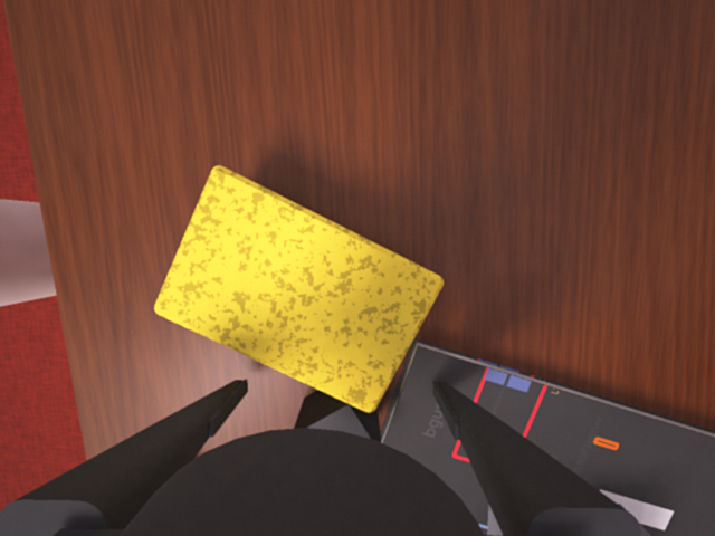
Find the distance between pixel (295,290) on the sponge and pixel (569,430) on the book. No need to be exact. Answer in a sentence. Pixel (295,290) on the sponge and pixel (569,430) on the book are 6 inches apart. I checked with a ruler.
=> As the crow flies, pixel (295,290) on the sponge to pixel (569,430) on the book is 6 inches.
